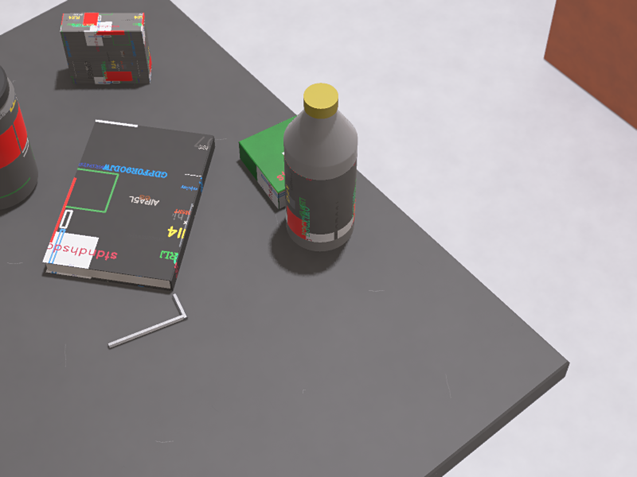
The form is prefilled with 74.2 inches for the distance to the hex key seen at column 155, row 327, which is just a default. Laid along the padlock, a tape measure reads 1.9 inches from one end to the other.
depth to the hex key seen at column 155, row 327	43 inches
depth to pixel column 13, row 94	43.4 inches
